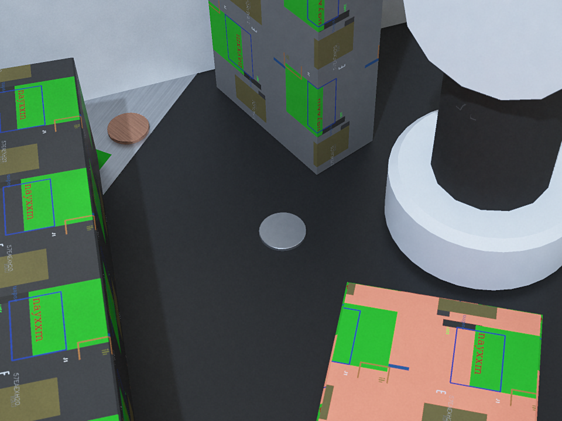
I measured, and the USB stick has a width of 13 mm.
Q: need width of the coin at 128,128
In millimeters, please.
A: 21 mm
